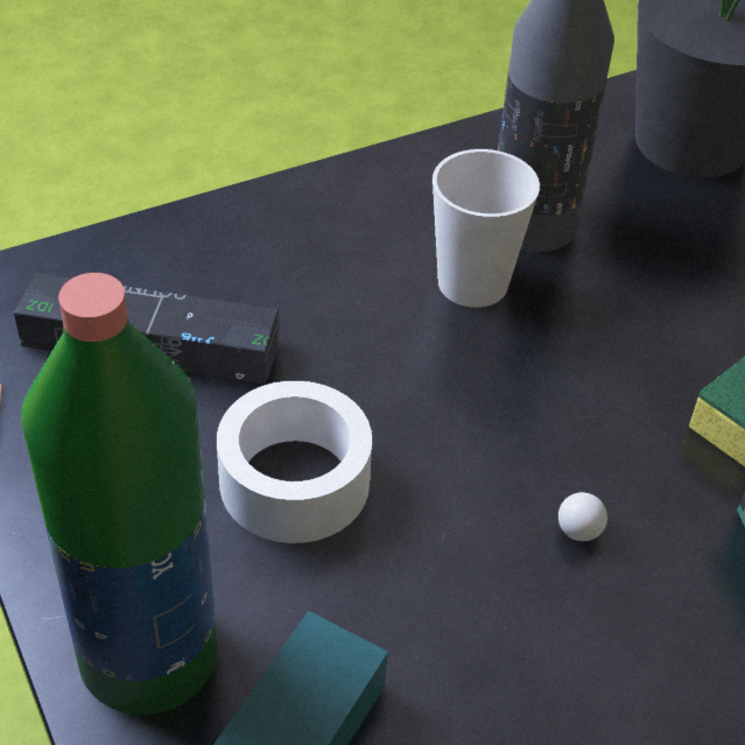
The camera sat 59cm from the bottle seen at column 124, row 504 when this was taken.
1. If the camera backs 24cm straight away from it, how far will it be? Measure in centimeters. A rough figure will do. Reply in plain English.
It works out to 83cm.
